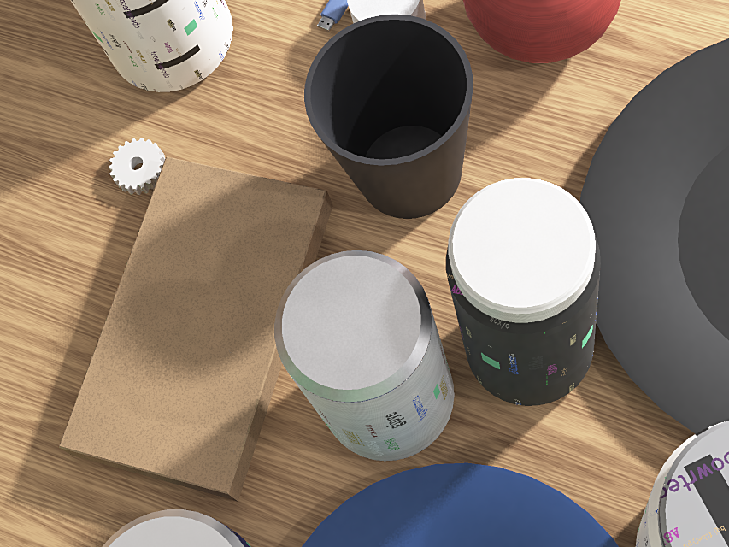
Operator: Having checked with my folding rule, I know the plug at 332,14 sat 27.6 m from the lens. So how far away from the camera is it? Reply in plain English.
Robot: I think there's been a mix-up: it looks like 27.6 inches, not 27.6 m.
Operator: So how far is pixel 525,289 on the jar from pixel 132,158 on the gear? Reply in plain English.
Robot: 11.2 inches
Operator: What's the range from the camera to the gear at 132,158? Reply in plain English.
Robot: It's about 27 inches away.
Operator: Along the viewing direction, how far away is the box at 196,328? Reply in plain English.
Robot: Estimated at 24.9 inches.
